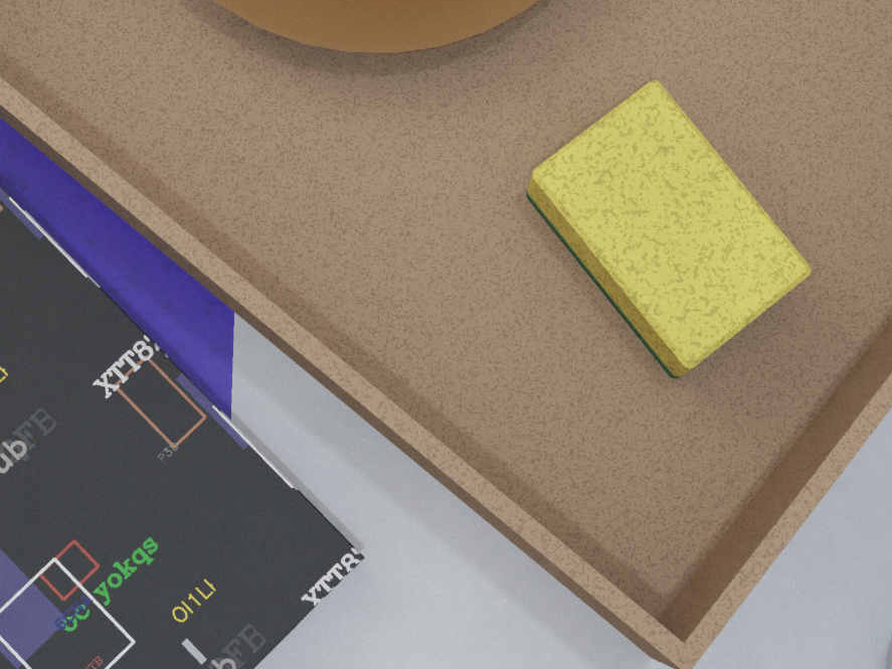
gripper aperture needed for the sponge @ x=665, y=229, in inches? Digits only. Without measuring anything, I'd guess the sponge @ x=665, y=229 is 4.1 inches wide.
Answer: 3.5
